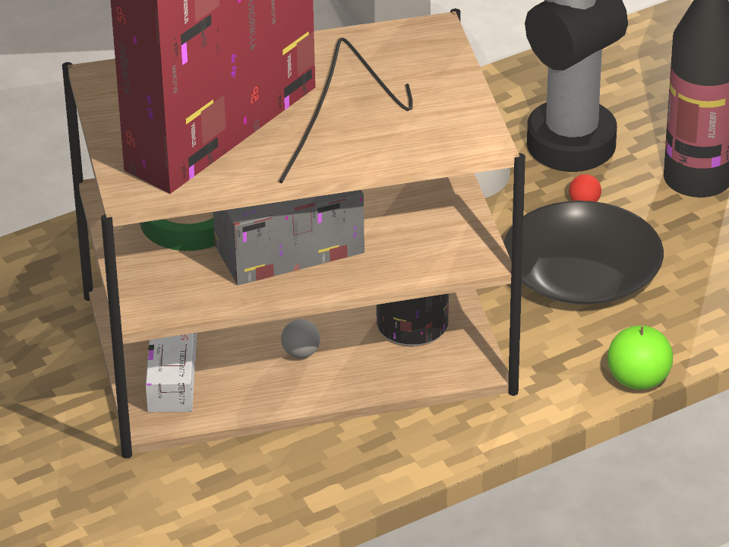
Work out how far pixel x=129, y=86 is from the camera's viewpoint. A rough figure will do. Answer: 2.7 m
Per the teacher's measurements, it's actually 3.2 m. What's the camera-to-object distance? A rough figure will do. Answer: 3.2 m
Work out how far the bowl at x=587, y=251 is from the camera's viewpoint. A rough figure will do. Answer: 3.7 m
